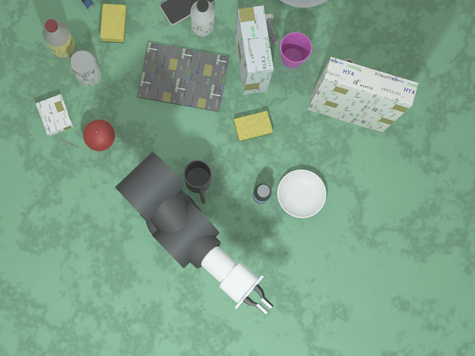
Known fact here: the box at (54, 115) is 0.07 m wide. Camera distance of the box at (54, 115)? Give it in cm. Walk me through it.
Real span ≈ 7.0 cm (your figure)
Endpoints: (42, 119), (67, 110)
Span in the image = √((67 − 42)² + (119 − 110)²) = 27 px
Focal length ≈ 810 px
Depth = focal length × real span / span in the image = 810 × 7.0 / 27 = 210.0 cm
